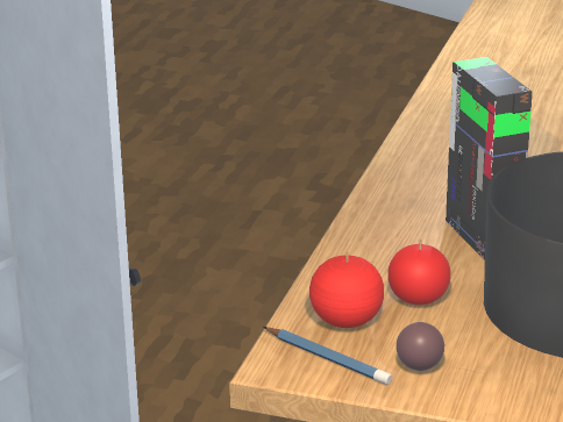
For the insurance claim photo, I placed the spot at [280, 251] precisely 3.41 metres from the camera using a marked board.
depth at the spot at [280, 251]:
3.41 metres
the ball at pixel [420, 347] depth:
1.31 metres
